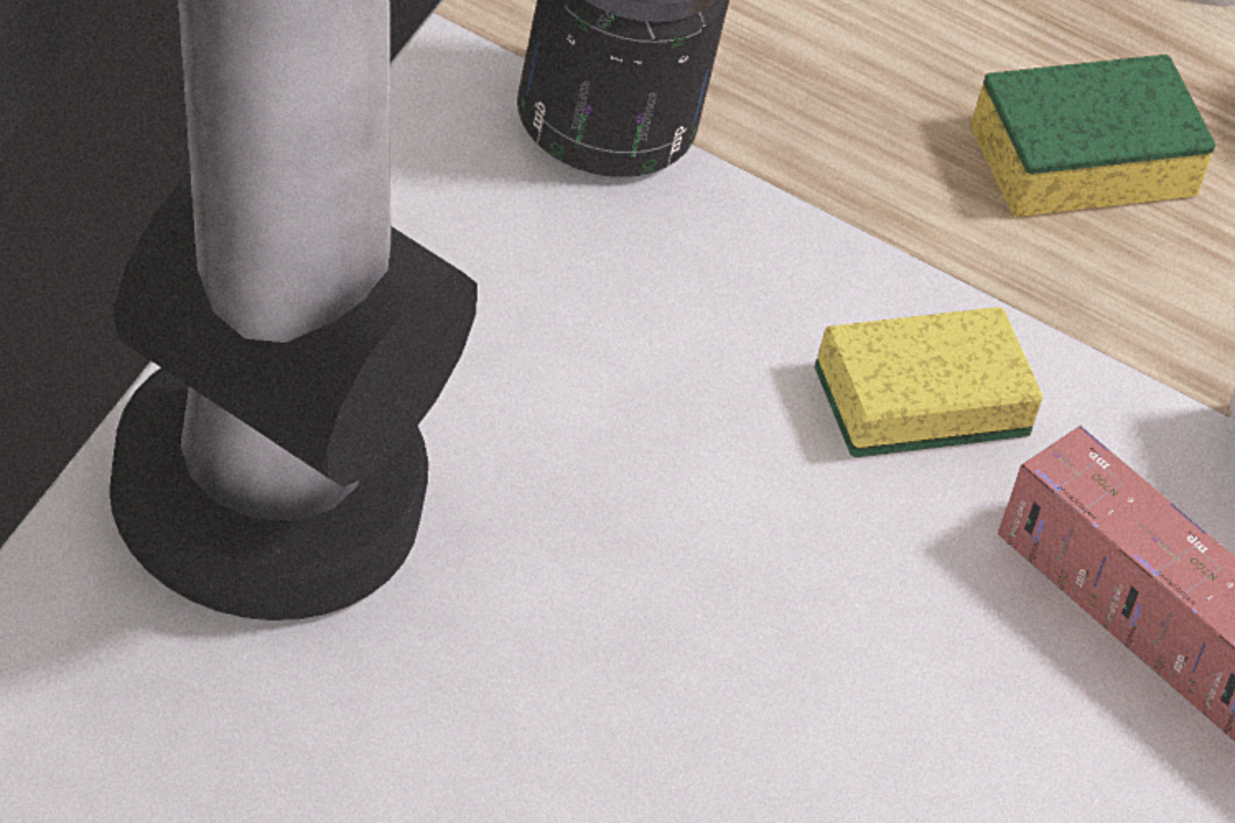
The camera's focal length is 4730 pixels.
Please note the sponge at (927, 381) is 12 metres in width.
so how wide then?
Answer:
Roughly 0.06 metres. The 12 metres figure must have the wrong number or unit.
